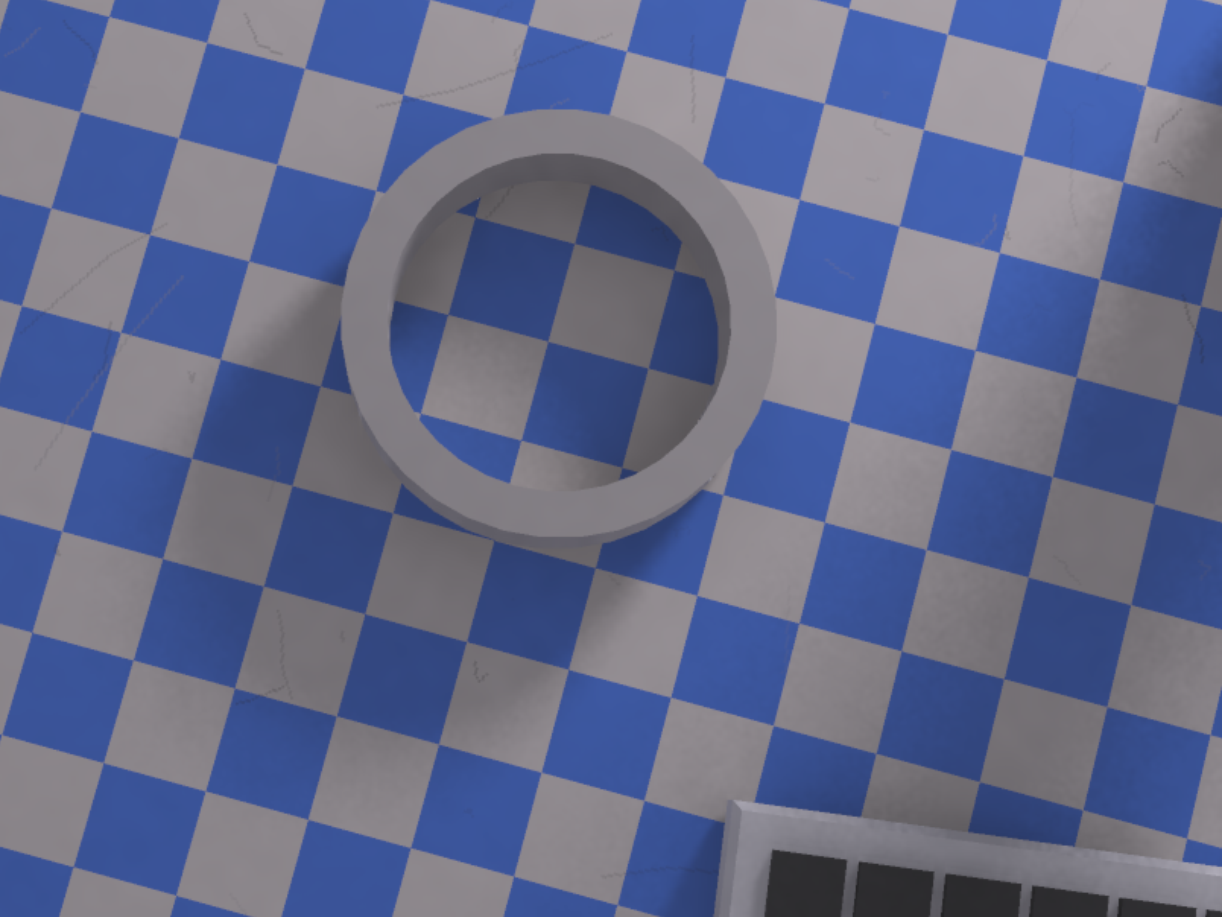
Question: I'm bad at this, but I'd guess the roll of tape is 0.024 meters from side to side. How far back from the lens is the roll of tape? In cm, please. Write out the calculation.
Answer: Physical size ≈ 9.6 cm
Edge pixels: (342, 329), (775, 329)
Apparent size = 775 - 342 = 433 px
Focal length ≈ 2420 px
Depth = focal length * physical size / apparent size = 2420 * 9.6 / 433 = 53.7 cm
